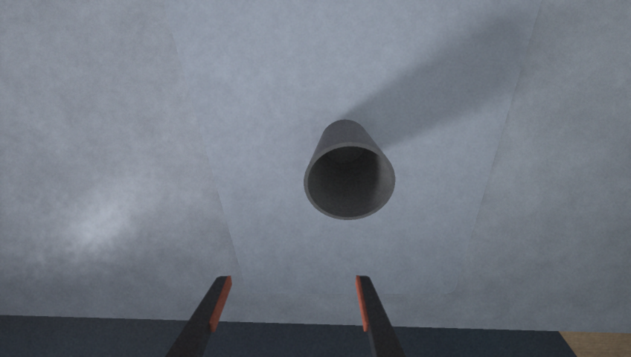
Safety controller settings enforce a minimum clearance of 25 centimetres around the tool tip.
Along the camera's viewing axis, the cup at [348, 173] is 27 centimetres out.
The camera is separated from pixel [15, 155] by 31 centimetres.
